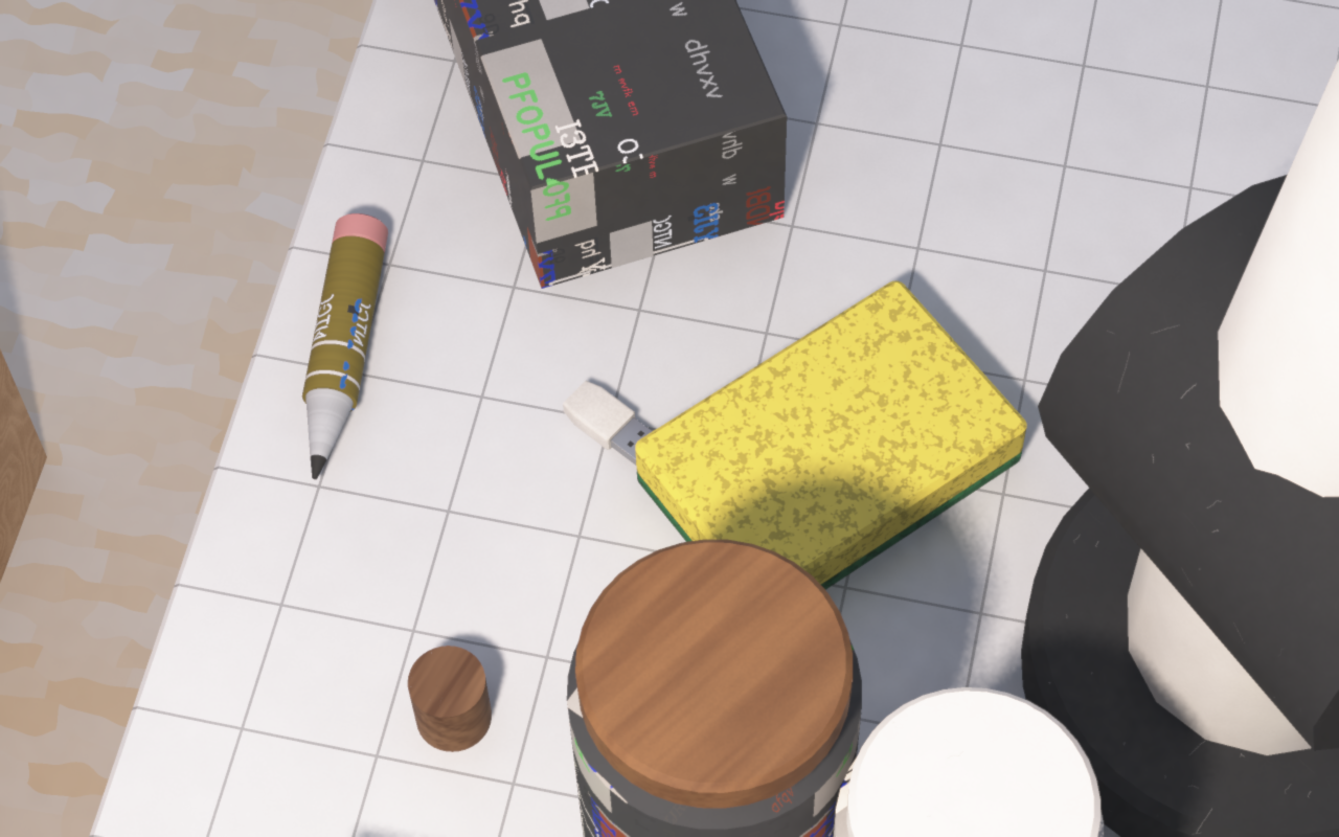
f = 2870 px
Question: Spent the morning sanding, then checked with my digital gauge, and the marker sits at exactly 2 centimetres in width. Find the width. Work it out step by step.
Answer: Real size = 2.0 cm (given)
There's nothing to calculate: the width is 2.0 cm.
